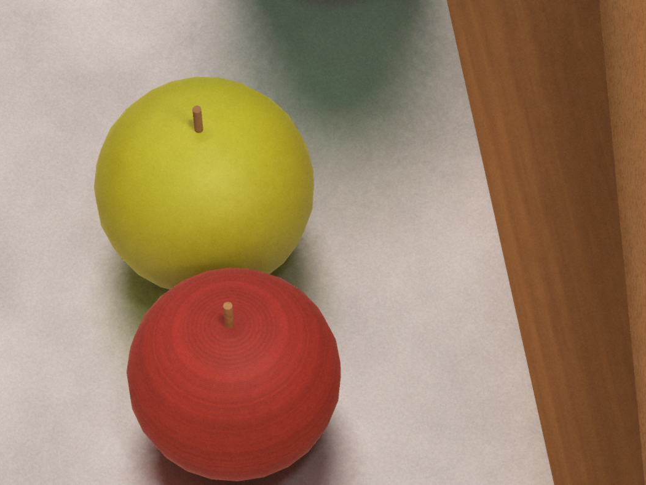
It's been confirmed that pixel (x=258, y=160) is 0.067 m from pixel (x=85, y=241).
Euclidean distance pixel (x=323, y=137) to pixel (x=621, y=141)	0.081 m
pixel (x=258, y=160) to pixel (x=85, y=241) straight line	0.067 m
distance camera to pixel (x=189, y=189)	0.679 m
